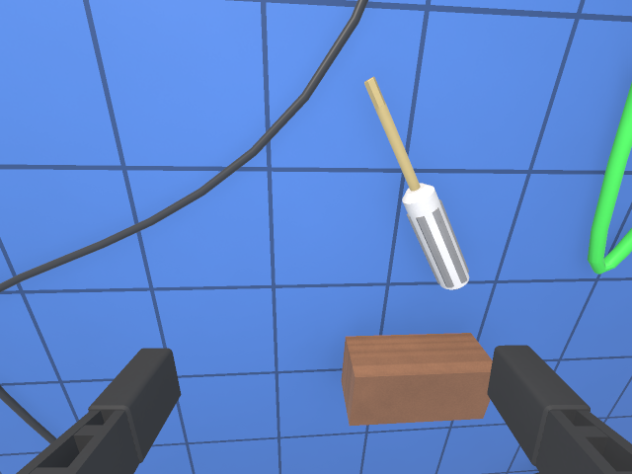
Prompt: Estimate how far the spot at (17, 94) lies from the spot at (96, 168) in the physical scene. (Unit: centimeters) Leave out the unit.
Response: 3.3

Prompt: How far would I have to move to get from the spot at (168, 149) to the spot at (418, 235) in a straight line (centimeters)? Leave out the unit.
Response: 11

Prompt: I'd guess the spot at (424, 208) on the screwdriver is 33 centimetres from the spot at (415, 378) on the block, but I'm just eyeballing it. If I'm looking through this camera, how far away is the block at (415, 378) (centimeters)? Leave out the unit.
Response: 14.6

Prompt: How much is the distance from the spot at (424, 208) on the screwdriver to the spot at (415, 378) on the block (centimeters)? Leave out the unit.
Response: 8.2

